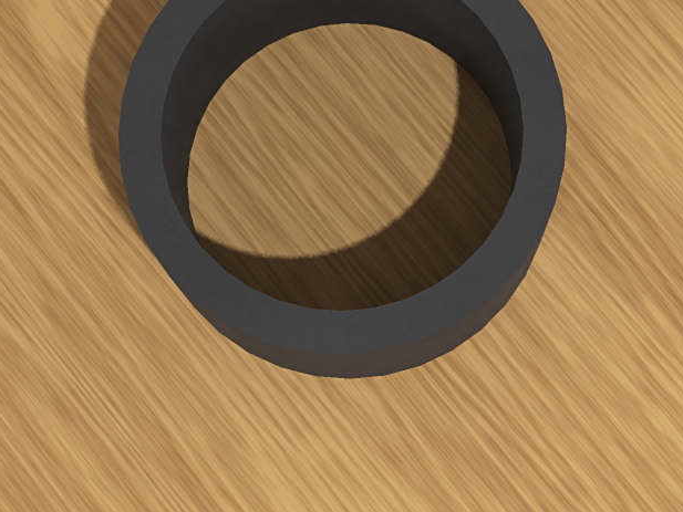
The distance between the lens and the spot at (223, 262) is 438 millimetres.
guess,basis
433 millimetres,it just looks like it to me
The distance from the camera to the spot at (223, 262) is 438 millimetres.
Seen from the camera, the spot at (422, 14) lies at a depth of 426 millimetres.
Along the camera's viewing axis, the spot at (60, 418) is 433 millimetres out.
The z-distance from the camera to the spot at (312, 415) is 431 millimetres.
